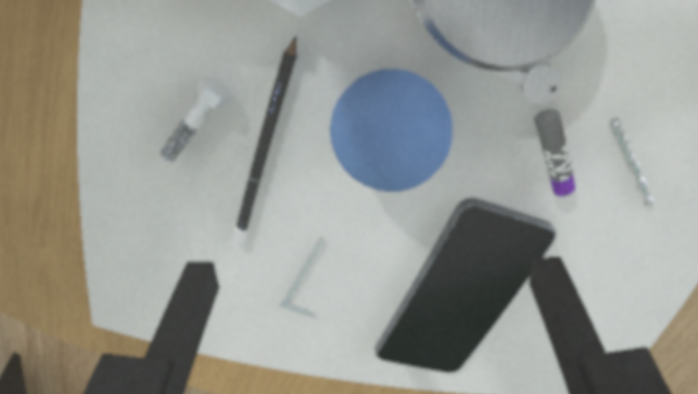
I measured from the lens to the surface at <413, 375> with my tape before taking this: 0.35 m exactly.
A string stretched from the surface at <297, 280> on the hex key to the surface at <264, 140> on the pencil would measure 0.093 m.
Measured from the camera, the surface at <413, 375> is 0.35 m away.
